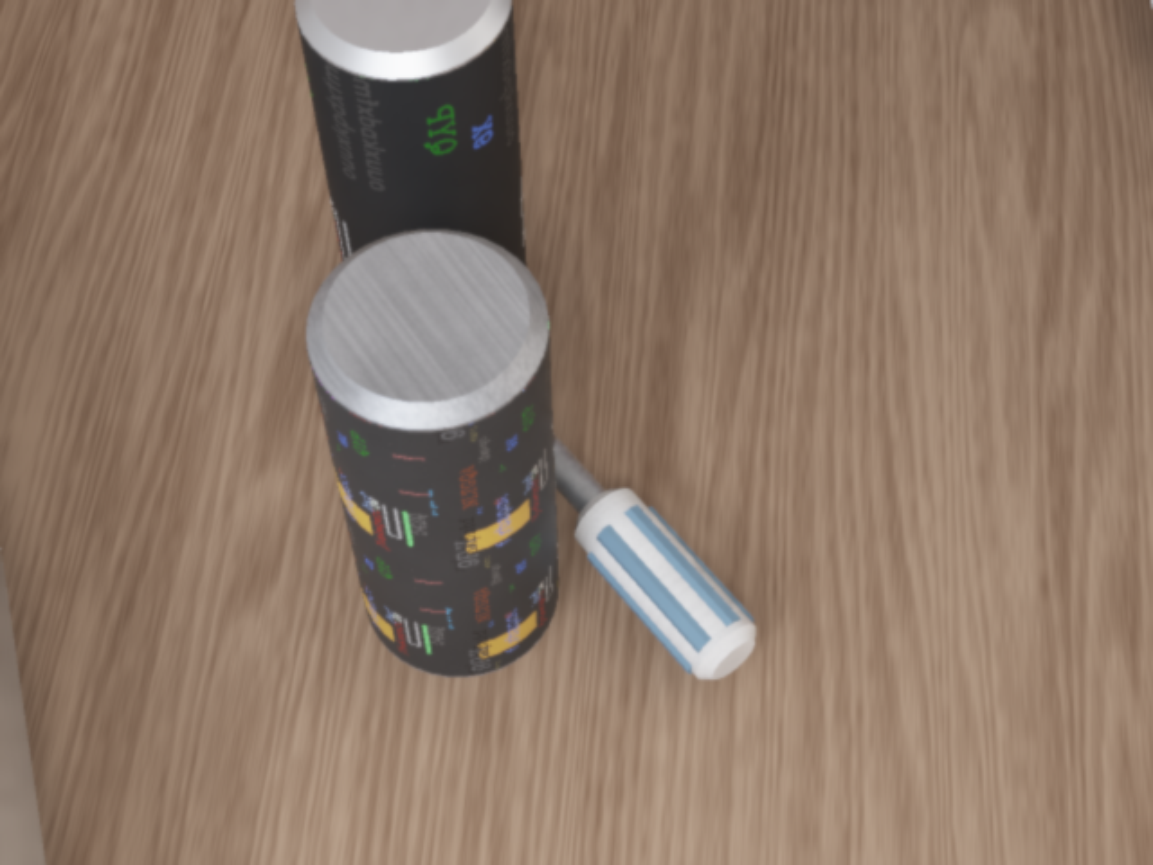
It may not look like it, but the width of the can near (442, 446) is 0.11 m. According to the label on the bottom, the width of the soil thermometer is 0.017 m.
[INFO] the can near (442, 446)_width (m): 0.11
